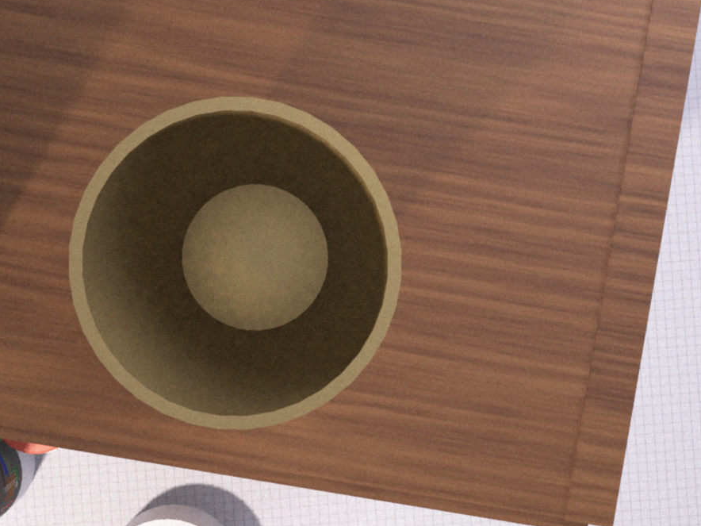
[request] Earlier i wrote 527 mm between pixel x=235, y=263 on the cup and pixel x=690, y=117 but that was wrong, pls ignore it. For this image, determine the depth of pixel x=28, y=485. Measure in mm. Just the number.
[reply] 861
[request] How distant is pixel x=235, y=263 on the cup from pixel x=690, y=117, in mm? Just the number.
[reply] 679
